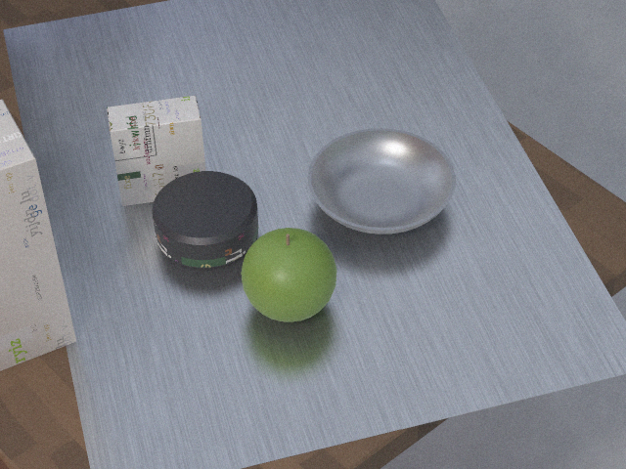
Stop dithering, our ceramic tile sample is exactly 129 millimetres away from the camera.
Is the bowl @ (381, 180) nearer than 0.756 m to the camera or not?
no
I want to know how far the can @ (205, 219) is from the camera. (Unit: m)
The distance from the camera to the can @ (205, 219) is 1.039 m.
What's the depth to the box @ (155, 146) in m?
The box @ (155, 146) sits 1.058 m from the camera.
